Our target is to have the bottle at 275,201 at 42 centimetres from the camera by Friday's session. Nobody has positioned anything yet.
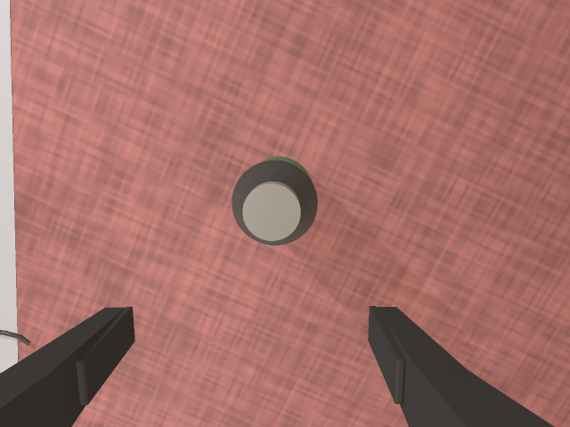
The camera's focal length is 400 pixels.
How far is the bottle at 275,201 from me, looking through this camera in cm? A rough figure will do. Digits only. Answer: 20
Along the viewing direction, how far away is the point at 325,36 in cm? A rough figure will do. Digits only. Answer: 29
